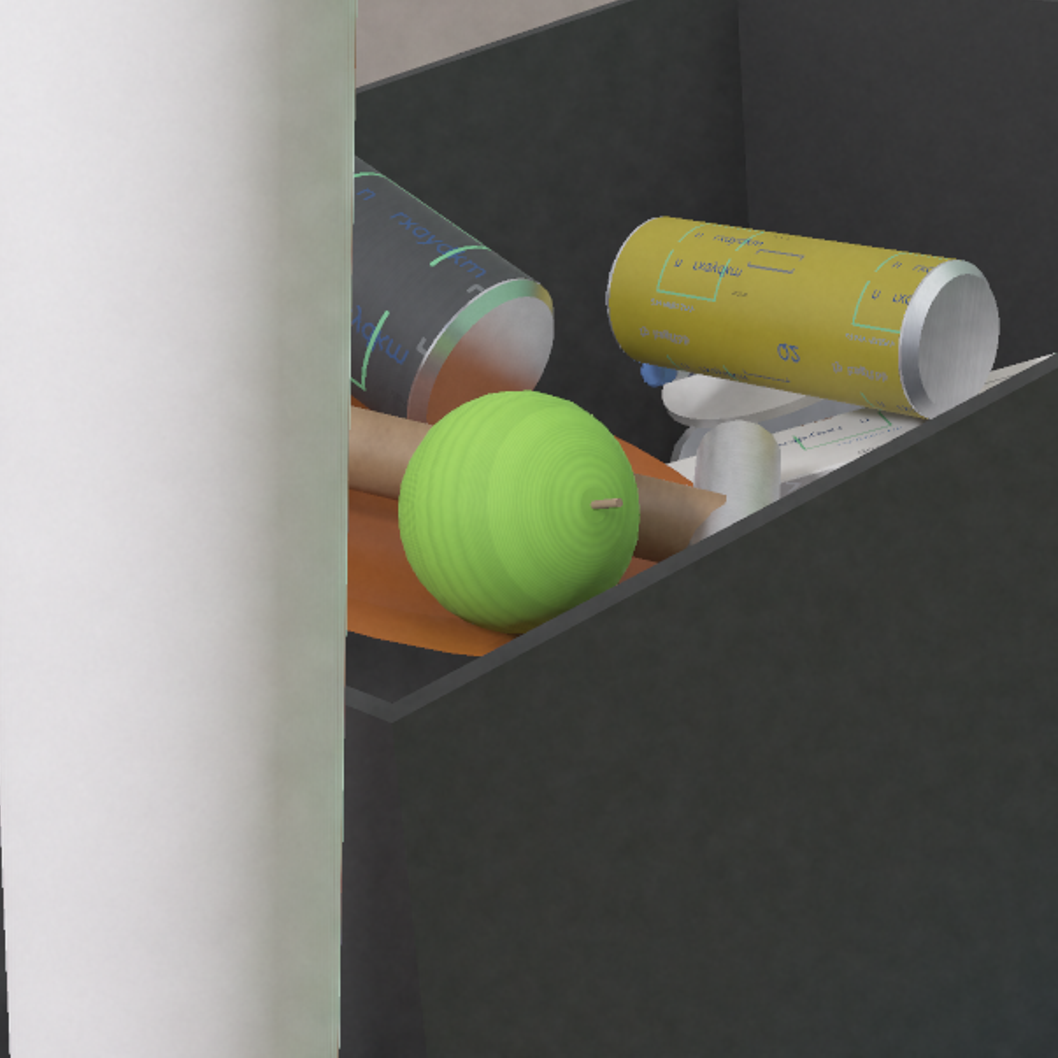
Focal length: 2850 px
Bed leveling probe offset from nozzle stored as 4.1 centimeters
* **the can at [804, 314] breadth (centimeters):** 5.2
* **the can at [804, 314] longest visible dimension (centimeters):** 13.8
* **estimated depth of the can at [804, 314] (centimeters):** 94.1
